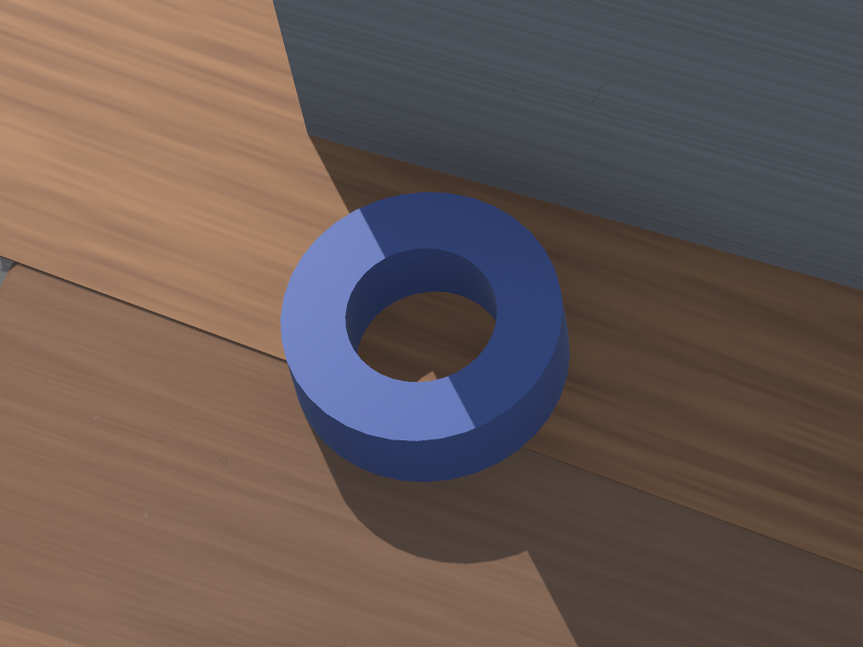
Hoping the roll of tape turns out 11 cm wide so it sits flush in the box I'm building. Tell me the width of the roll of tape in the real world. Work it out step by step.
Distance ~ 94.4 cm
Endpoints: (290, 372), (562, 301)
Size in the image = sqrt((562 - 290)**2 + (372 - 301)**2) = 281 px
Focal length ~ 4520 px
True size = distance * size in the image / focal length = 94.4 * 281 / 4520 = 5.9 cm
